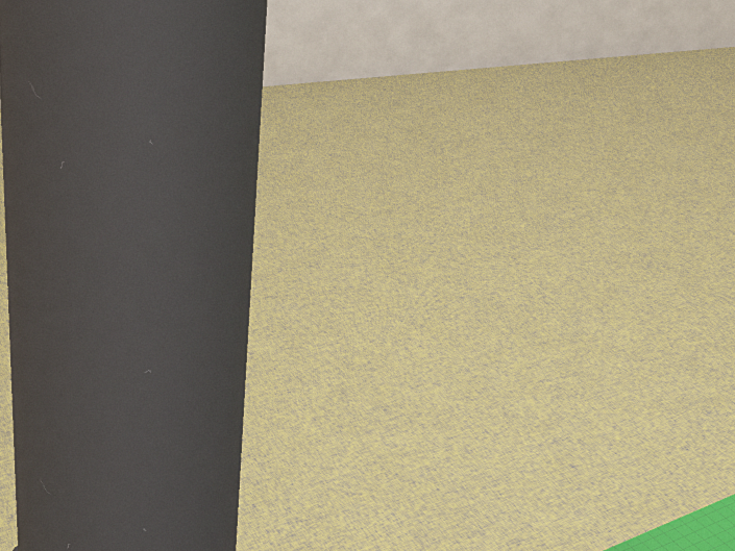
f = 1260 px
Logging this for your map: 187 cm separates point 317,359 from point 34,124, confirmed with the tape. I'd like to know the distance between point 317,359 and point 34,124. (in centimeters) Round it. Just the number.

187

